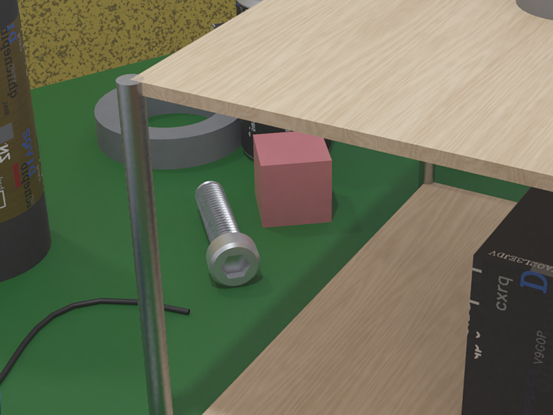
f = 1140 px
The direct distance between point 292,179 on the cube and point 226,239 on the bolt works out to 8 cm.
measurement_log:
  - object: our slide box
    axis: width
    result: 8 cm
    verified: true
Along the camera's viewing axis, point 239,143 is 84 cm out.
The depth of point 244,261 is 68 cm.
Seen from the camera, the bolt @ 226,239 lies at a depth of 67 cm.
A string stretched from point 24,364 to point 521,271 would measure 28 cm.
